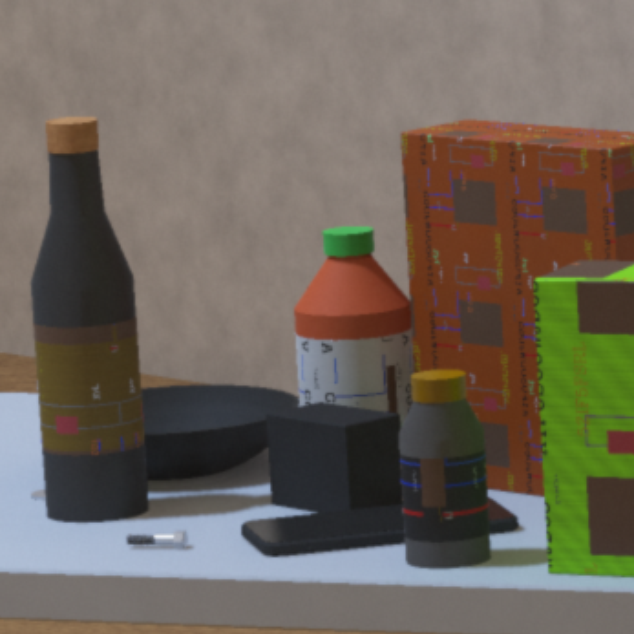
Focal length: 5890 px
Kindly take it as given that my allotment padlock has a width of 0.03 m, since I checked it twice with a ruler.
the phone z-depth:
3.31 m
